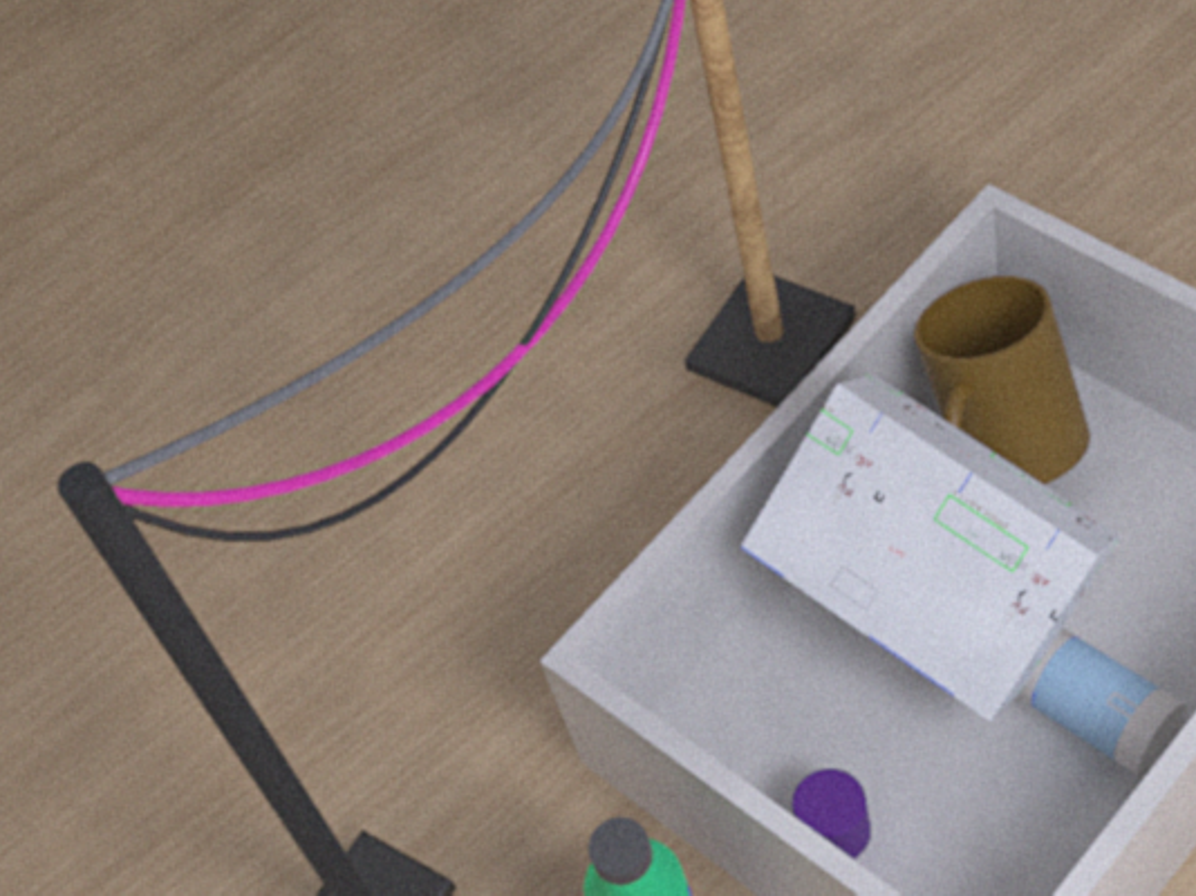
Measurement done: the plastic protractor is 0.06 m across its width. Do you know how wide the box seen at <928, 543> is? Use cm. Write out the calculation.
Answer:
Depth ~ 114.9 cm
Edges: (794, 457), (1058, 630)
Size in the image = sqrt((1058 - 794)**2 + (630 - 457)**2) = 316 px
Focal length ~ 2190 px
Physical size = depth * size in the image / focal length = 114.9 * 316 / 2190 = 16.6 cm
